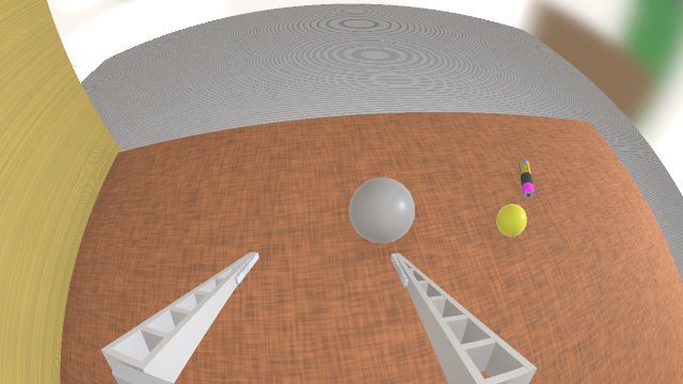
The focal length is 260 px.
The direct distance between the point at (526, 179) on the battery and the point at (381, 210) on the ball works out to 25 centimeters.
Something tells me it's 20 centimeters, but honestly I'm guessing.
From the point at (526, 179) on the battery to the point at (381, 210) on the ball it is 25 centimeters.
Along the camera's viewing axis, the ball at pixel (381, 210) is 22 centimeters out.
